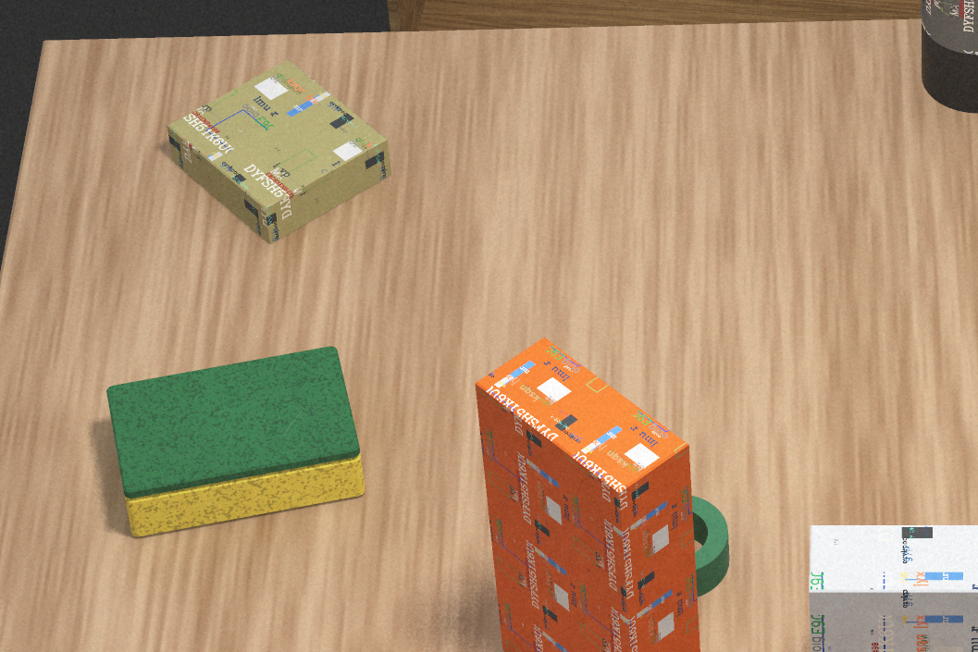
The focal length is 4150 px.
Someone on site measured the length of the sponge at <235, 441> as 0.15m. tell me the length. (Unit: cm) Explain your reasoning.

Real size ≈ 15.0 cm (your figure)
Answer: 15.0 cm
